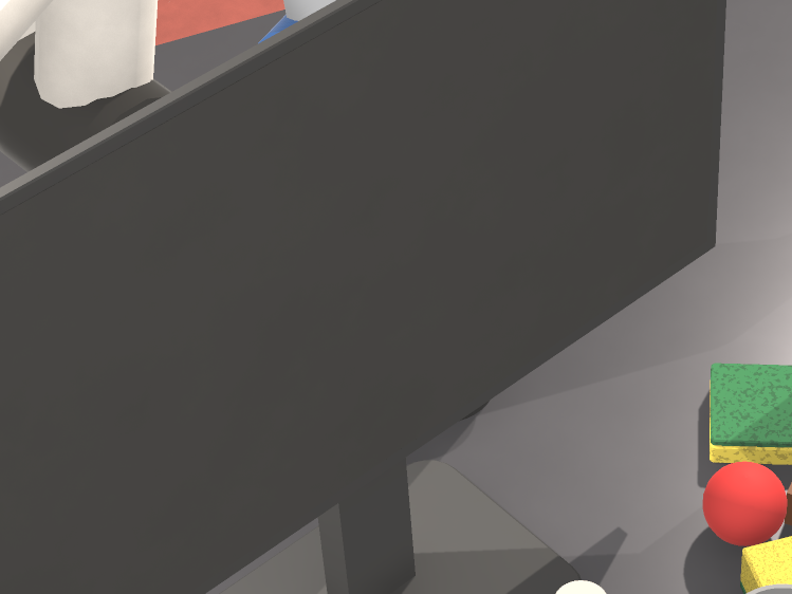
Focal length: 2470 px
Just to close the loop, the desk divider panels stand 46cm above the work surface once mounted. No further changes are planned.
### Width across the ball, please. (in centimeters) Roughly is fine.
6cm

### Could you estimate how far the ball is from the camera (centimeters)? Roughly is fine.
163cm

